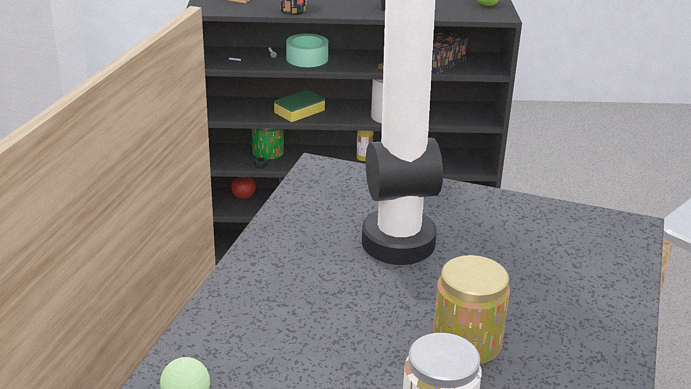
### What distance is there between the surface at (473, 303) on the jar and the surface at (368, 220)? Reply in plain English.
The direct distance between the surface at (473, 303) on the jar and the surface at (368, 220) works out to 30.3 cm.

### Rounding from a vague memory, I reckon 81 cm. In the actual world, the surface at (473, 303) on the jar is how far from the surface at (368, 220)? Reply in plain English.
The distance from the surface at (473, 303) on the jar to the surface at (368, 220) is 30.3 cm.

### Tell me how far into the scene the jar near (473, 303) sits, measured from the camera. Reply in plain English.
The z-distance from the camera to the jar near (473, 303) is 110.1 cm.

